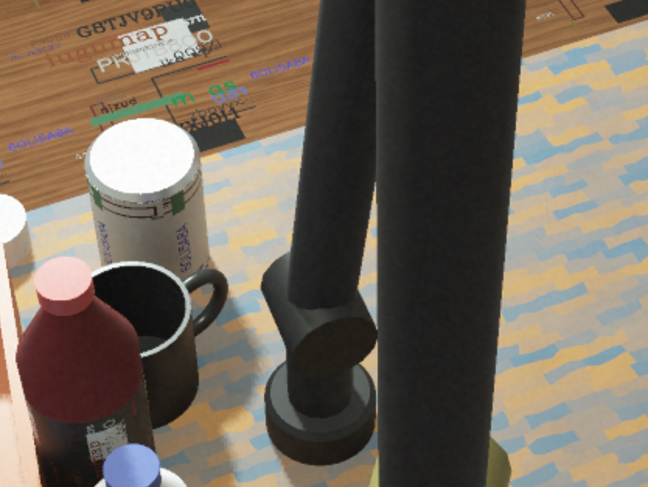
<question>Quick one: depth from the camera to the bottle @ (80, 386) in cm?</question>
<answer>91.7</answer>
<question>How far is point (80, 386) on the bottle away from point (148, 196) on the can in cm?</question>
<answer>18.6</answer>
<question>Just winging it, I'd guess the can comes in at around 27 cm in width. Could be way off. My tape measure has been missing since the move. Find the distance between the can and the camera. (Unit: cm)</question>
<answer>106.7</answer>
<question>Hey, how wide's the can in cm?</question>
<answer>7.1</answer>
